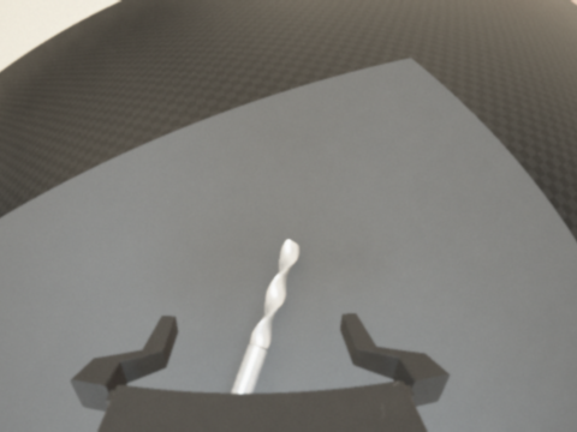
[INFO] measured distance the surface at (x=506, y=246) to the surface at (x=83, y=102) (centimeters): 228.1
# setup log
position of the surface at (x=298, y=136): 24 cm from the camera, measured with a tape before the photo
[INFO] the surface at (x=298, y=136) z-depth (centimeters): 24
